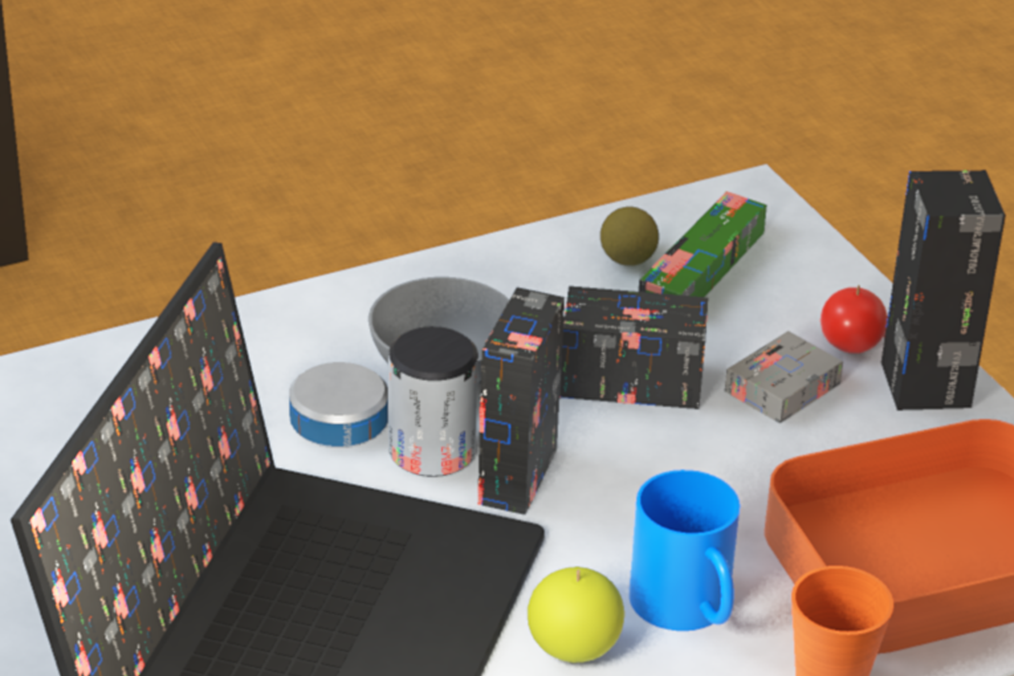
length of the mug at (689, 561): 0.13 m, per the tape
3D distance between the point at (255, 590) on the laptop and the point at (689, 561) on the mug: 0.35 m
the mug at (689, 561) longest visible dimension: 0.13 m
